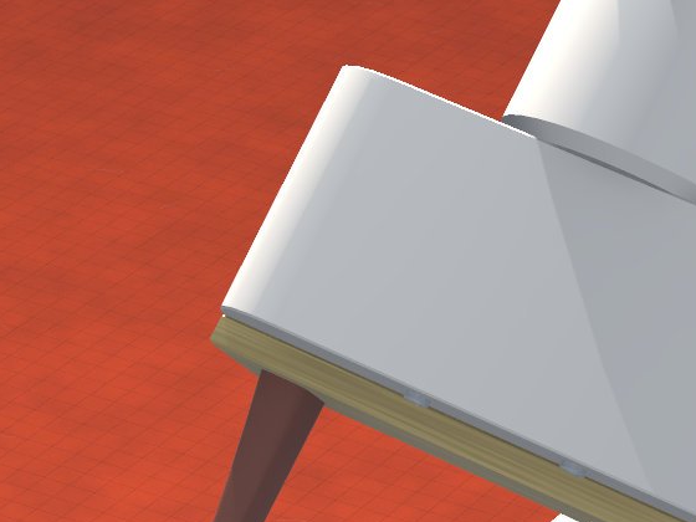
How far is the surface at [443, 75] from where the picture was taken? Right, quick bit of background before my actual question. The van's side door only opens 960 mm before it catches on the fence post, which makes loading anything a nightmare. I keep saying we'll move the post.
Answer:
Estimated at 3404 mm.
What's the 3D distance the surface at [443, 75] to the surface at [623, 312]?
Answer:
2532 mm
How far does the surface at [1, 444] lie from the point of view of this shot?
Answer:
2882 mm from the camera.
